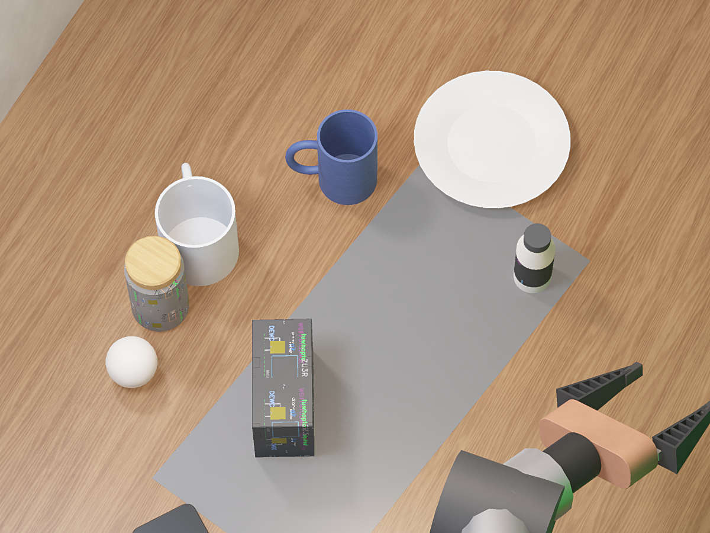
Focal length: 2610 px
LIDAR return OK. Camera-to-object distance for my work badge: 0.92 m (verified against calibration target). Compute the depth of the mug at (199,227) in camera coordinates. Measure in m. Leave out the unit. 3
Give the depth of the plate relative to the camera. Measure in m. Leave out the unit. 3
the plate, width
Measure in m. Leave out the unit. 0.2
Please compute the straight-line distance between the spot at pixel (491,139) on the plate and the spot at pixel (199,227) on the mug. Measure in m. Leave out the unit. 0.4
